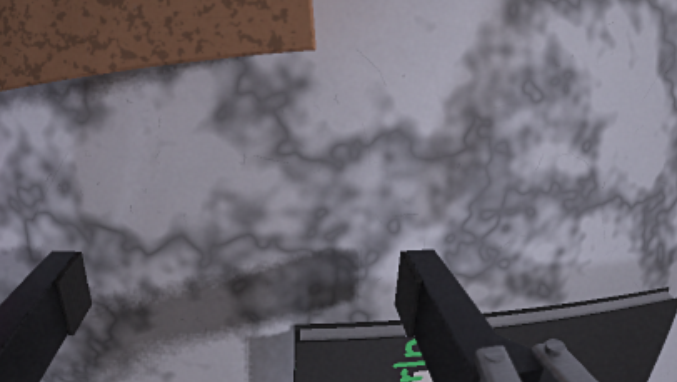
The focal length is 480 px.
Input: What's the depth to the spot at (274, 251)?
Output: 15.2 cm
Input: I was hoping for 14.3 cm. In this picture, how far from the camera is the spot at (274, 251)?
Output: 15.2 cm
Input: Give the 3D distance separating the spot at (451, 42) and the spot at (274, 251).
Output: 8.6 cm
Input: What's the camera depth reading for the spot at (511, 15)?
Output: 13.7 cm
